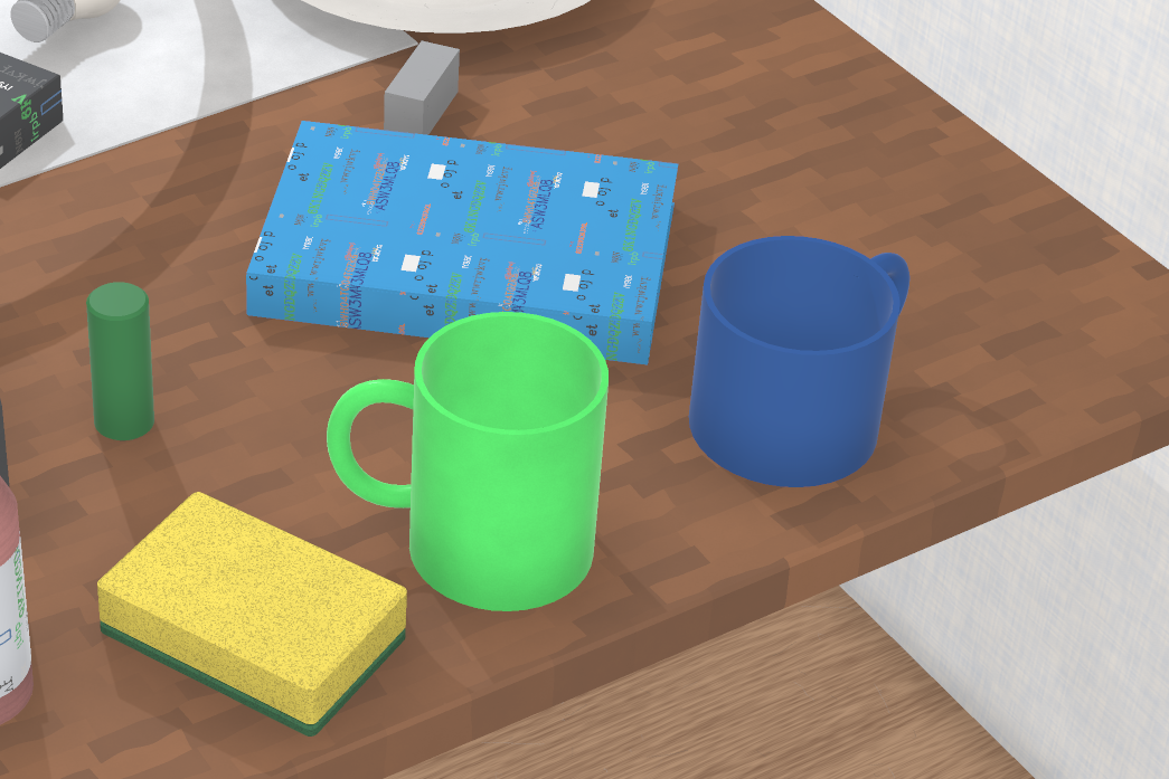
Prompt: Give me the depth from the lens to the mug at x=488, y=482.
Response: 111.3 centimetres

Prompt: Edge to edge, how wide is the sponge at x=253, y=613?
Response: 7.4 centimetres

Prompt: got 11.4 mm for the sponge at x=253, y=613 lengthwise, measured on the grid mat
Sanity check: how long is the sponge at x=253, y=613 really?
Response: Roughly 11.4 centimetres. The 11.4 mm figure must have the wrong number or unit.

